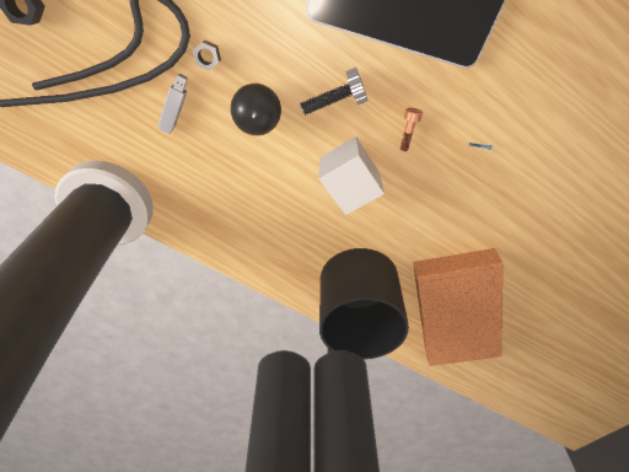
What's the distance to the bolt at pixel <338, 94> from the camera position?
Roughly 35.6 cm.
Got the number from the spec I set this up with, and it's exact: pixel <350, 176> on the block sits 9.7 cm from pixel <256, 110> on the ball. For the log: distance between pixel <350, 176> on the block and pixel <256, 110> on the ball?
The answer is 9.7 cm.
